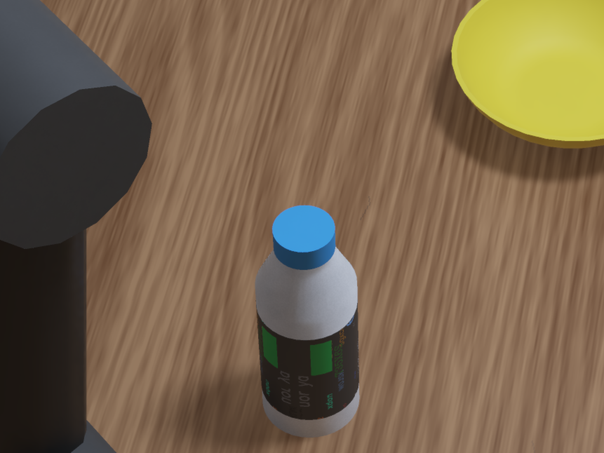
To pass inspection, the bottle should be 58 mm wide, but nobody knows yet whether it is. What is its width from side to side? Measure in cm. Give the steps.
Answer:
Depth ≈ 121.0 cm
Endpoints: (257, 323), (357, 319)
Size in pixels = √((357 − 257)² + (323 − 319)²) = 100 px
Focal length ≈ 2460 px
Physical size = depth × size in pixels / focal length = 121.0 × 100 / 2460 = 4.9 cm
